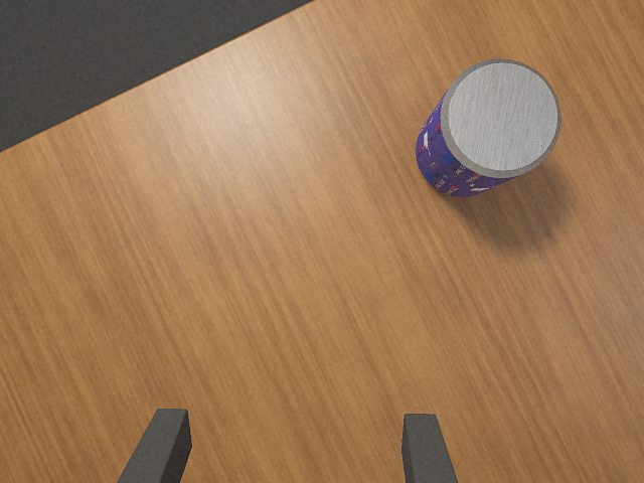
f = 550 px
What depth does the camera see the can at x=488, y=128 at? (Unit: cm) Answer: 33.1 cm
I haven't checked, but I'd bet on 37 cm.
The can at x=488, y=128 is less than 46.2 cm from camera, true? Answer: yep
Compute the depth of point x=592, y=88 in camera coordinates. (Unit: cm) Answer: 44 cm
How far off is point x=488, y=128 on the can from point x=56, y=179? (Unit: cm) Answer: 34 cm
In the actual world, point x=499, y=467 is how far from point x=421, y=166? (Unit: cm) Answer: 24.6 cm
